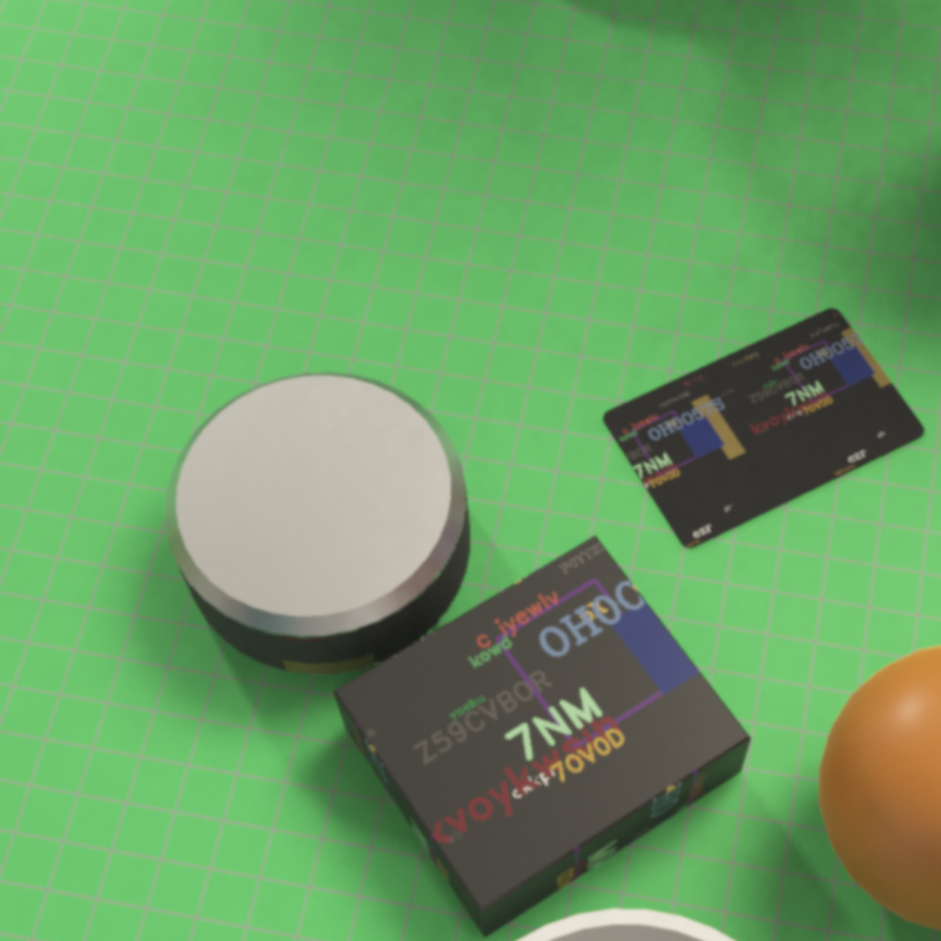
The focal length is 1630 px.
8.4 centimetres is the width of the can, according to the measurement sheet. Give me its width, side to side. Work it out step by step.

Actual span = 8.4 cm (your figure)
Answer: 8.4 cm
